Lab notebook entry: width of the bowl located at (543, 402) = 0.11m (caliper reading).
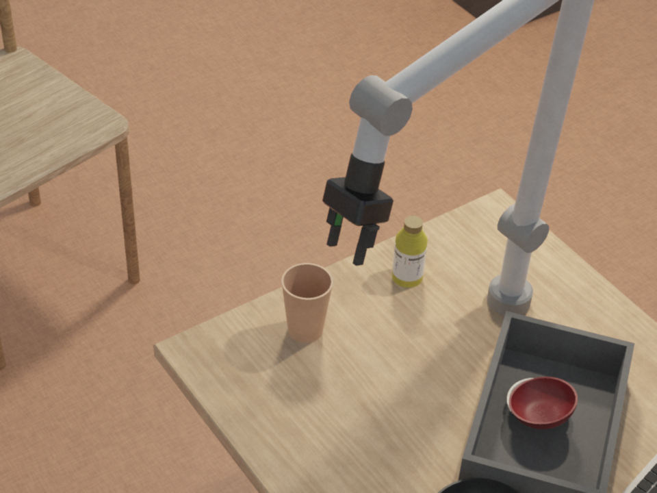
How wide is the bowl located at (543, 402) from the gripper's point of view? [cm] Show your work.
Actual size = 11.0 cm, as given
So the width is 11.0 cm.
